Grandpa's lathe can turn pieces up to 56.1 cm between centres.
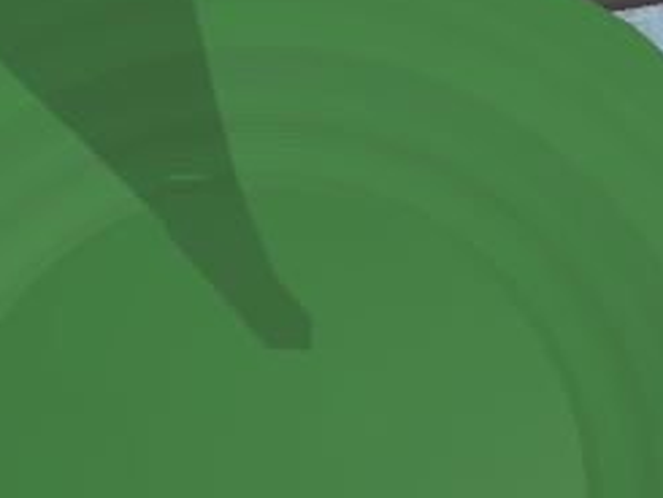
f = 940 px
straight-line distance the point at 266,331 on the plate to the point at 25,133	6.6 cm
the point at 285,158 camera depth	20.3 cm
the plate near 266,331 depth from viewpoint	20.6 cm
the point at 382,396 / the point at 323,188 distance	4.8 cm
